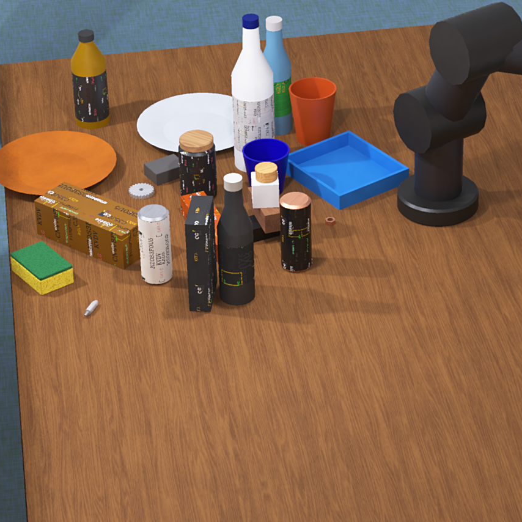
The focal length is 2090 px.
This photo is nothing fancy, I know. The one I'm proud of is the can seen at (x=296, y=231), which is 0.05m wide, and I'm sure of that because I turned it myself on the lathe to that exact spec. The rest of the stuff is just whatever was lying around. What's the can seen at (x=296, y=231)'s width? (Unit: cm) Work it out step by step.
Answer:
True size = 5.0 cm (given)
So the width is 5.0 cm.
